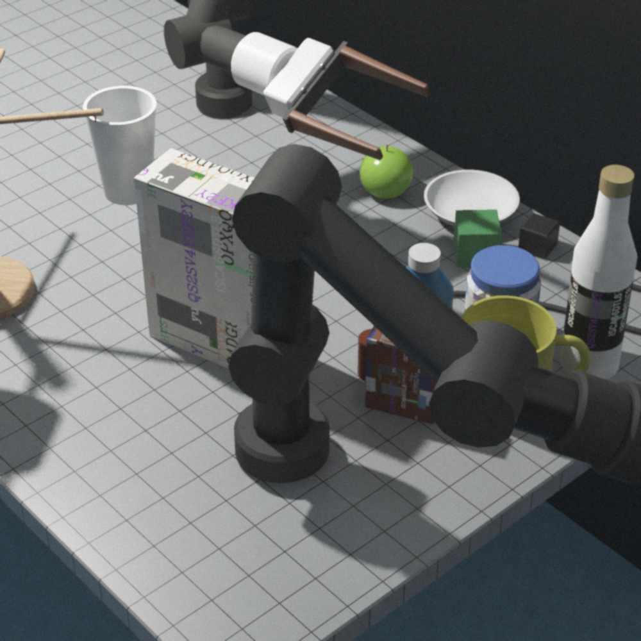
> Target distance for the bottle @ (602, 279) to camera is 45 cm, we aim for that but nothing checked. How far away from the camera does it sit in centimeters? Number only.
142
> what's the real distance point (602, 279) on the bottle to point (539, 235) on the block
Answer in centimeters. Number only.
23
